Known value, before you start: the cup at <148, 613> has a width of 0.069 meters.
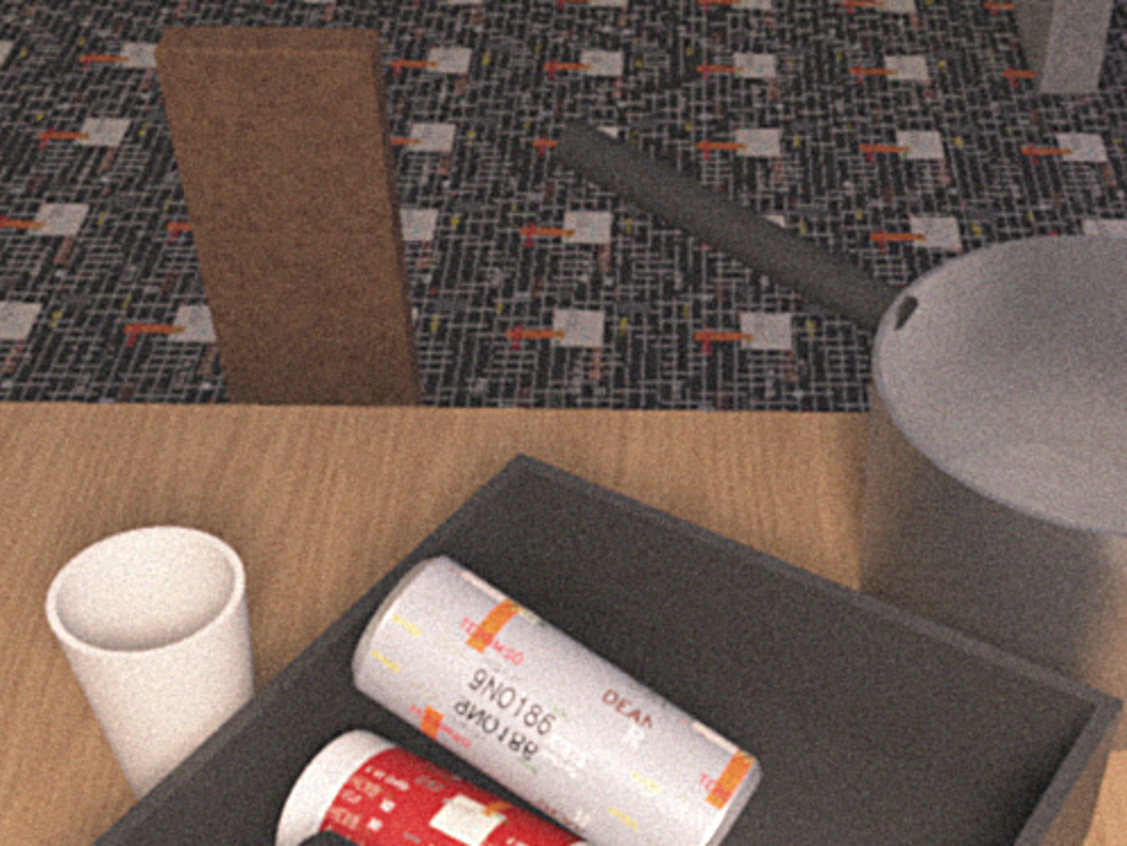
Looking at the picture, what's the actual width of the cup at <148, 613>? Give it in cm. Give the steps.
Real size = 6.9 cm (from the question)
No estimate is needed, so the answer is 6.9 cm.
